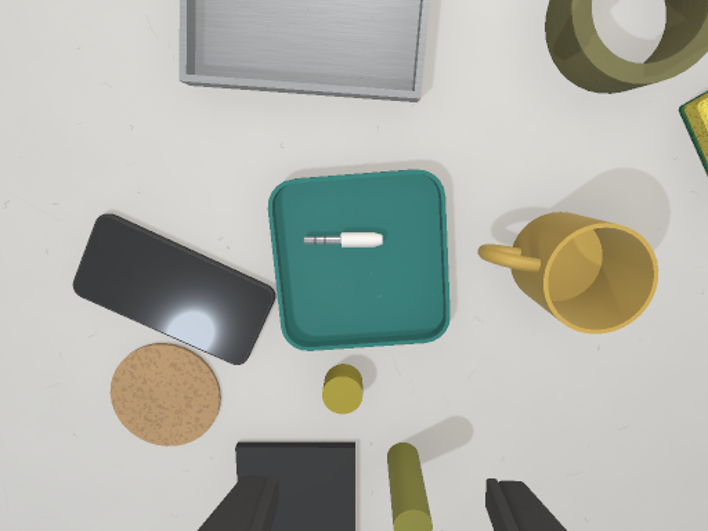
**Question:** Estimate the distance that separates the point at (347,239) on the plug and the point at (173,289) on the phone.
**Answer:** ~14.8 centimeters

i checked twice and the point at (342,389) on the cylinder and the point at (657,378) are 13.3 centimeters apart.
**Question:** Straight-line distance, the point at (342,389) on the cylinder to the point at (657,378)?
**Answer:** I get 13.3 centimeters.

